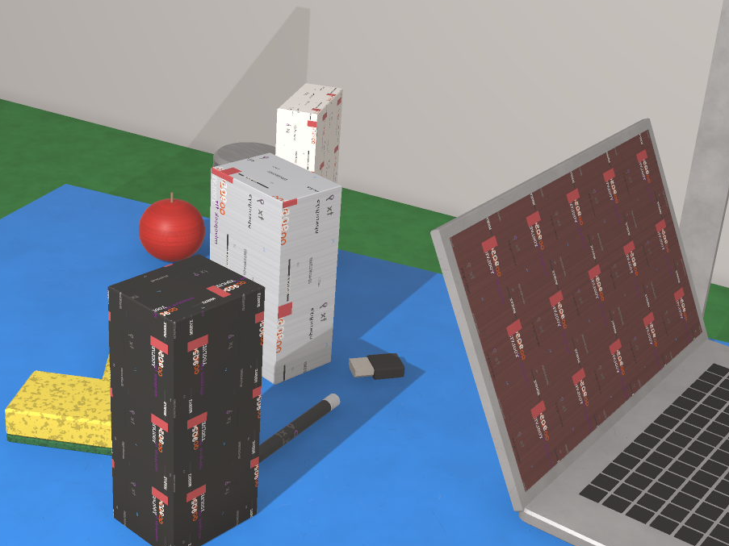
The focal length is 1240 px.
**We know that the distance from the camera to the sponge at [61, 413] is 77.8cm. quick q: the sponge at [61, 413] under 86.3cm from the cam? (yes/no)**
yes

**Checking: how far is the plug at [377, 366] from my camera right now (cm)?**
~88.7cm

